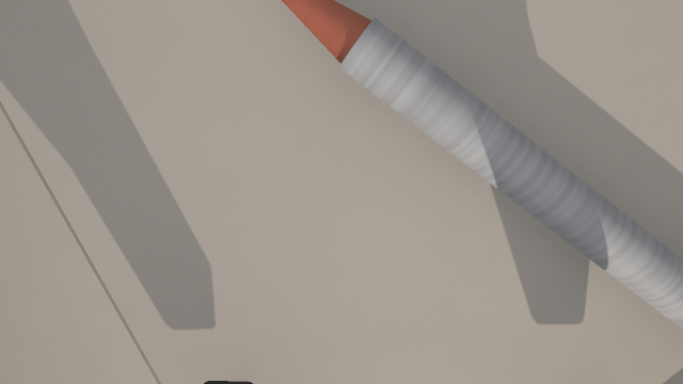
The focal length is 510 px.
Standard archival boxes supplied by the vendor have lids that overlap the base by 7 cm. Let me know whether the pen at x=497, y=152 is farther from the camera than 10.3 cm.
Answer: Nope
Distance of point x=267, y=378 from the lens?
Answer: I'd say 11 cm.
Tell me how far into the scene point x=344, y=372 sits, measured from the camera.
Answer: Roughly 10.9 cm from the viewpoint.
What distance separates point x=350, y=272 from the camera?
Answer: The depth is 10.4 cm.
